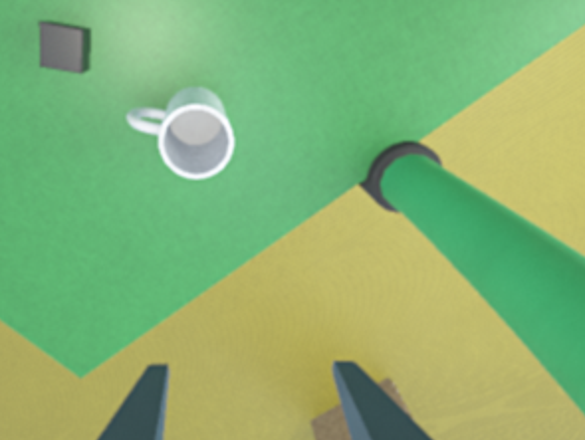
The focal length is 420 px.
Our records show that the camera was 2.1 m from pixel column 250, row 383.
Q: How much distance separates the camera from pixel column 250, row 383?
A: 2.1 m
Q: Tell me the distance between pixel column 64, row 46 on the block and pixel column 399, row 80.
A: 0.463 m
